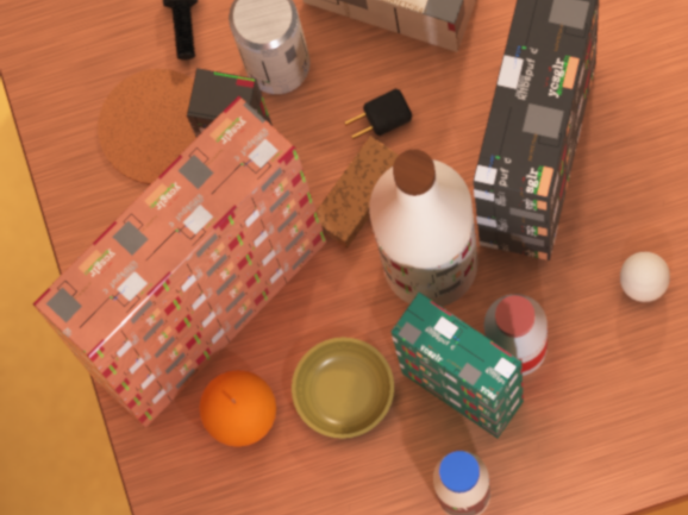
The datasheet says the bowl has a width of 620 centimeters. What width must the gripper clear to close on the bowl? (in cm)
I think there's been a mix-up: it looks like 8 centimeters, not 620 centimeters.
